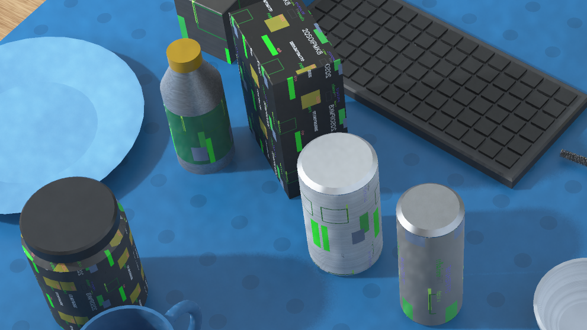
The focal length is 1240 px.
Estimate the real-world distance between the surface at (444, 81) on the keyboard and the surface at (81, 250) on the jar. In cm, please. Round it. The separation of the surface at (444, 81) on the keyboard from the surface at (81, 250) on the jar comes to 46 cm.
46
